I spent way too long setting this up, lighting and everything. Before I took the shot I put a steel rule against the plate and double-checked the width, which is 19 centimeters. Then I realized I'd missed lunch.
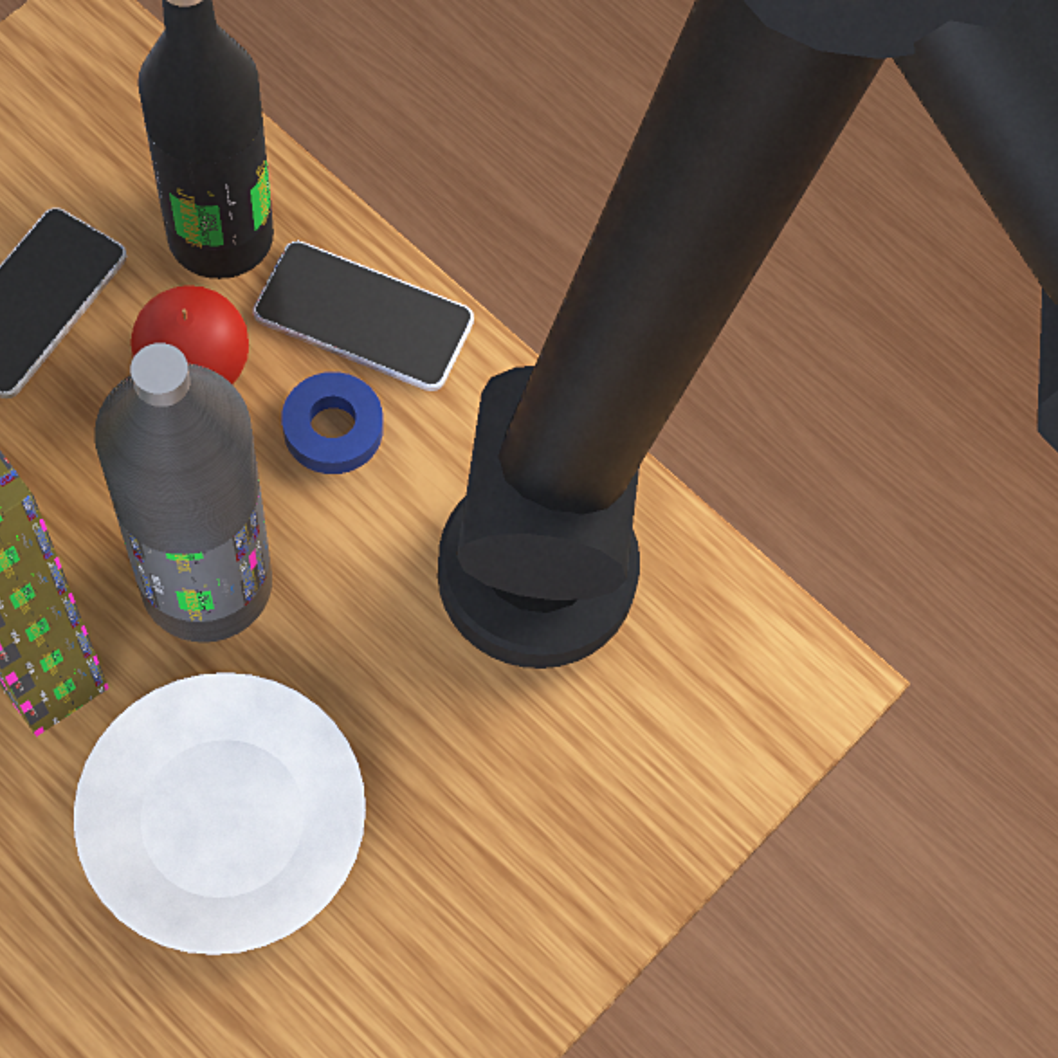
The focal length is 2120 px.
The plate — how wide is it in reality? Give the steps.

Physical size = 19.0 cm (as stated)
There's nothing to calculate: the width is 19.0 cm.
